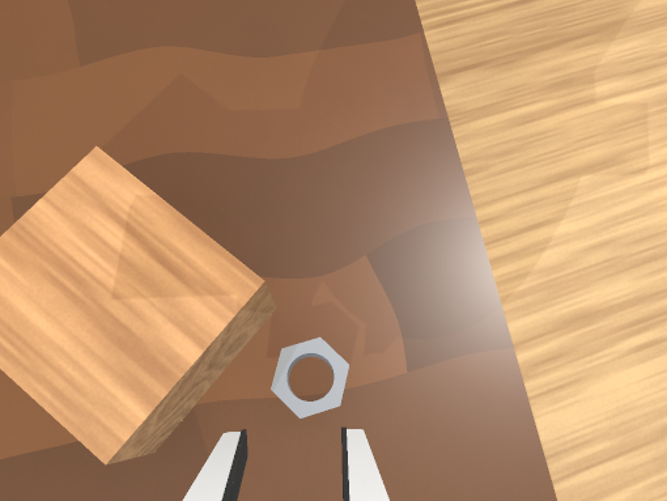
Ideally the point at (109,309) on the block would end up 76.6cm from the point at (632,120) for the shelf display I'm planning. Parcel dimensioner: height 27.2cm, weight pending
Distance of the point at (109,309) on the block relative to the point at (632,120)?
17.6cm
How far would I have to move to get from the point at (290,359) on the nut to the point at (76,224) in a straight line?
6.4cm
